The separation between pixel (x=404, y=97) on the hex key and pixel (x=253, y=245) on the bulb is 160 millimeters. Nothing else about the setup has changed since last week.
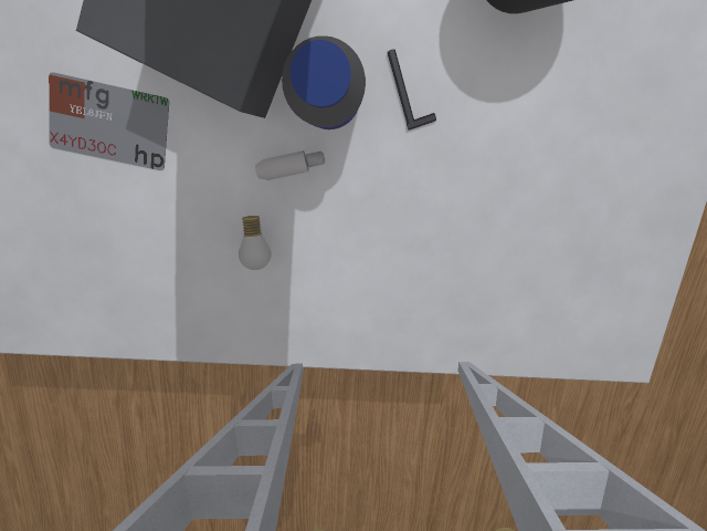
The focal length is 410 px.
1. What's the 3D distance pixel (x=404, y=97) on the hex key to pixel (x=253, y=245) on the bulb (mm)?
160
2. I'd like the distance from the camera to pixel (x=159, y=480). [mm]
1312
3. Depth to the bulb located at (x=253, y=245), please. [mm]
318
